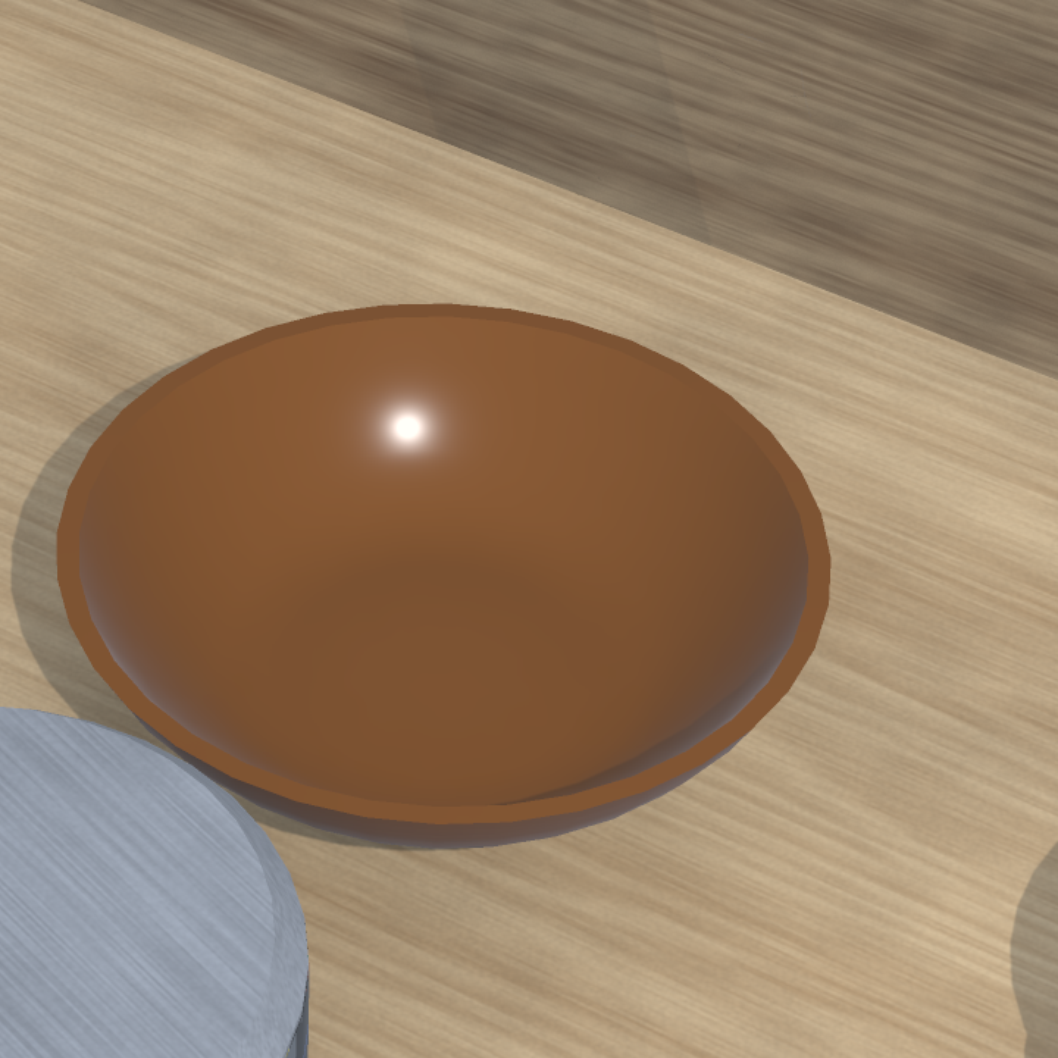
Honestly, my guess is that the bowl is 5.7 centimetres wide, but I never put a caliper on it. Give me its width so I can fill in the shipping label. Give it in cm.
10.2

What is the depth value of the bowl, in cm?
57.8

